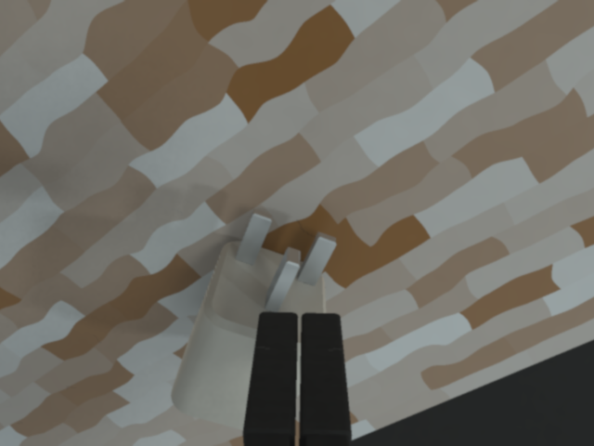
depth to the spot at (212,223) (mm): 153
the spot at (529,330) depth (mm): 173
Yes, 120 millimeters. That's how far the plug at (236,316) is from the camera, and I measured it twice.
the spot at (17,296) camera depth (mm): 169
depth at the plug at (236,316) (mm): 120
